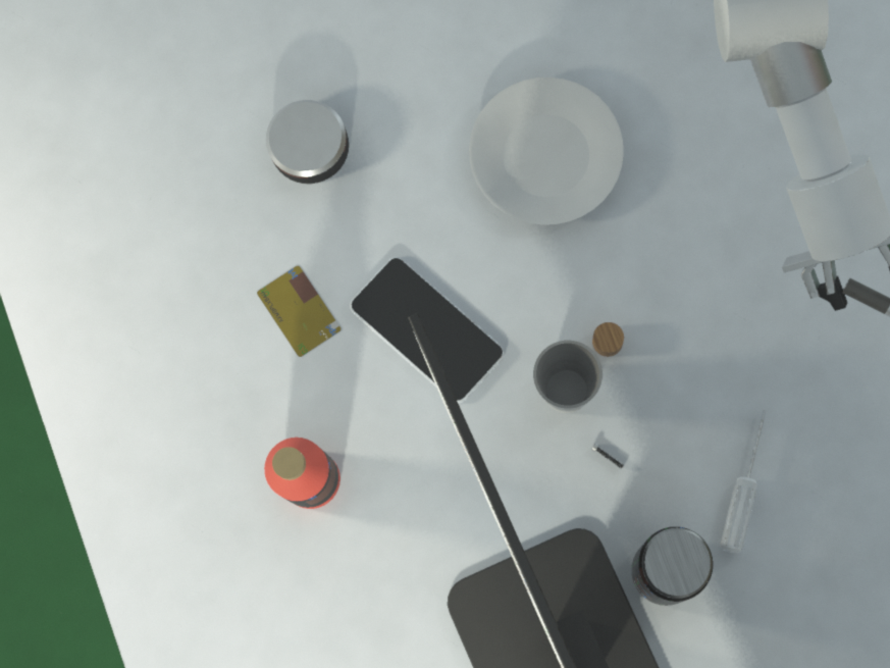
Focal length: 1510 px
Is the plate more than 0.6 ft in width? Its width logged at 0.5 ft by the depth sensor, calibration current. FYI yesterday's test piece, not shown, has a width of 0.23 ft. nope
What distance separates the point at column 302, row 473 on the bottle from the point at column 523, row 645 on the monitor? 0.9 ft
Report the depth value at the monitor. 4.6 ft
